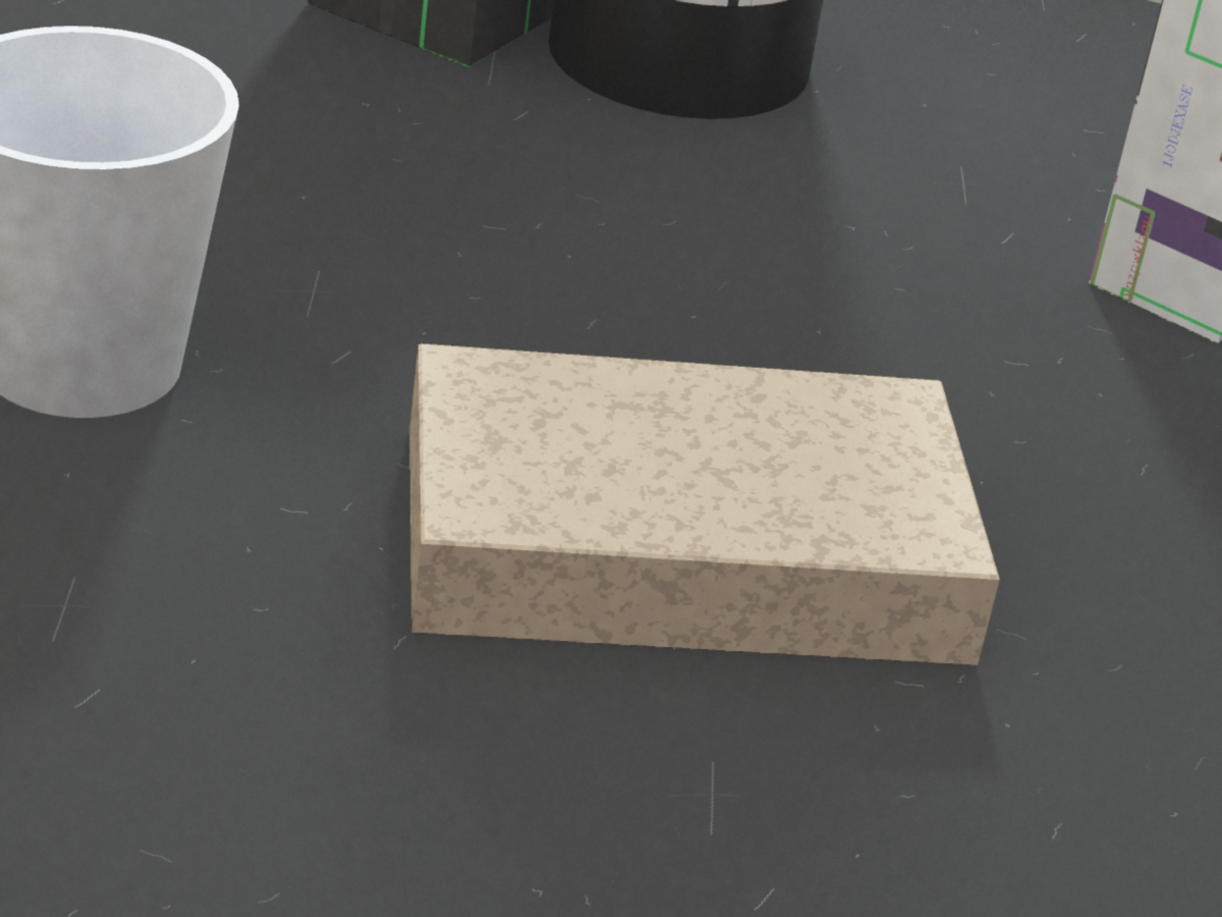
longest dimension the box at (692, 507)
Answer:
Roughly 13.9cm at its longest.
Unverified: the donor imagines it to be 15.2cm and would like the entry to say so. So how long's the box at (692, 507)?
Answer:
Estimated 13.9cm.
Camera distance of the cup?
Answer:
67.1cm, roughly.
